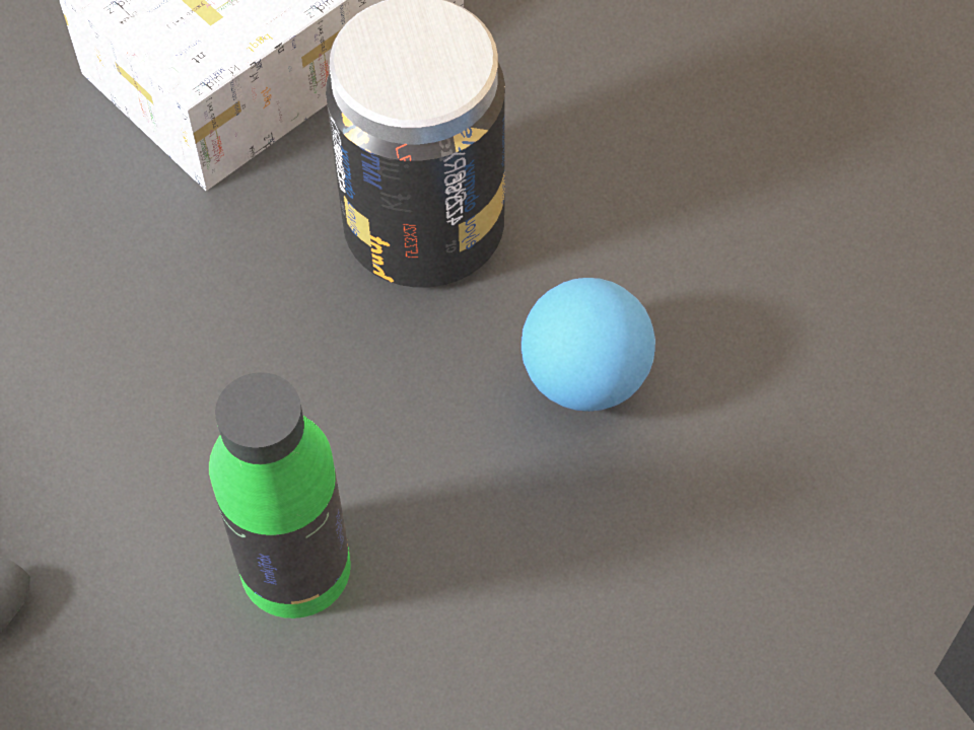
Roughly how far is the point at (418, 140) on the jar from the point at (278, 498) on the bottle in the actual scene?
About 16.2 centimeters
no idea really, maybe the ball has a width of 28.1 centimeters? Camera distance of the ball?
About 74.6 centimeters
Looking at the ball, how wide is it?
About 5.6 centimeters
